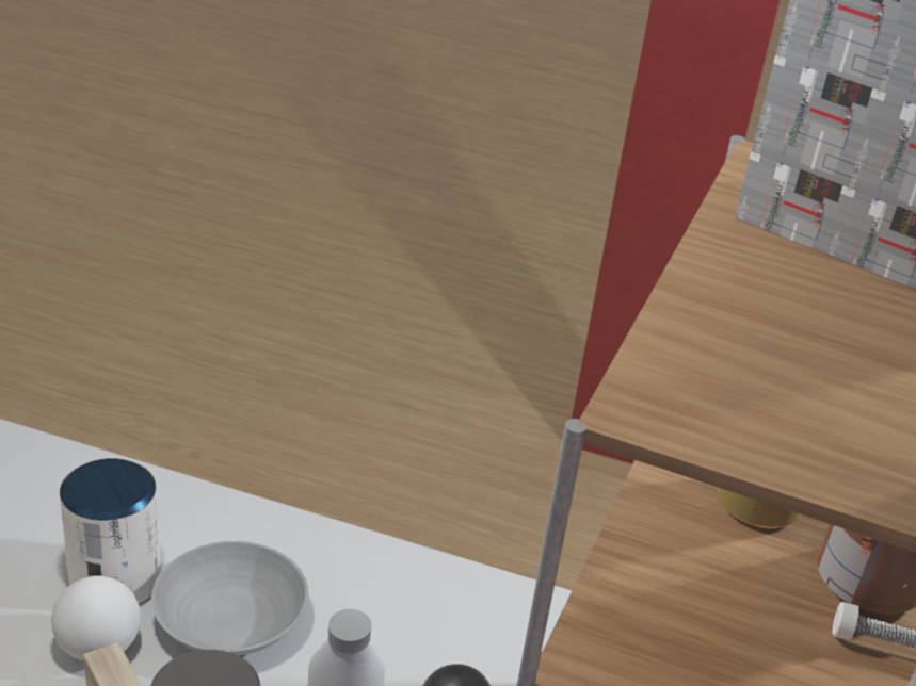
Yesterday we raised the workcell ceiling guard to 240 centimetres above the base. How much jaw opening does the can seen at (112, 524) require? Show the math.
Distance from the camera: about 106.3 cm
Edge pixels: (64, 533), (158, 529)
Apparent size = sqrt((158 - 64)^2 + (533 - 529)^2) = 94 px
Focal length: about 1330 px
Real size = distance from the camera * apparent size / focal length = 106.3 * 94 / 1330 = 7.5 cm
